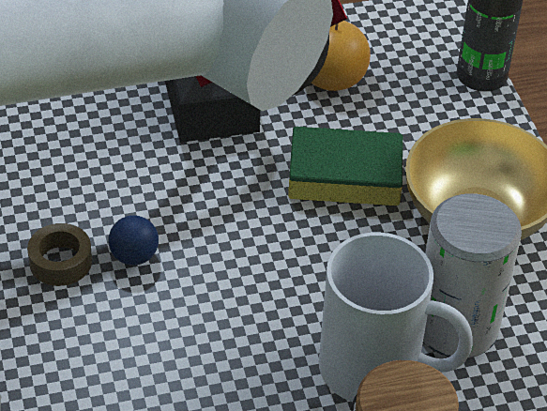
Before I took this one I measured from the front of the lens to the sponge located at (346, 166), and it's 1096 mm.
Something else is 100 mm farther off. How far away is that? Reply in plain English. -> It works out to 1196 mm.
